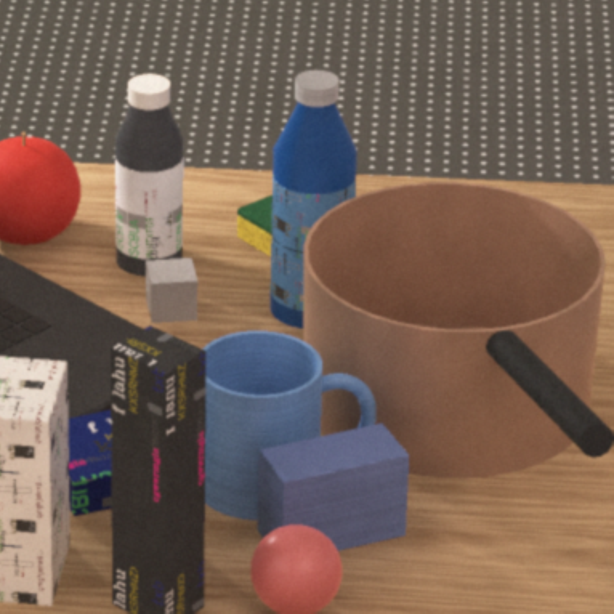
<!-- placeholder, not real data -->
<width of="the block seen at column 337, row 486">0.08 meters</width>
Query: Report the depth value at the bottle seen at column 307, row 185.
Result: approx. 2.37 meters
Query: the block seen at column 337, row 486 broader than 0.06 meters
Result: yep
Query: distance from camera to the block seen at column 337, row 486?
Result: approx. 2.16 meters
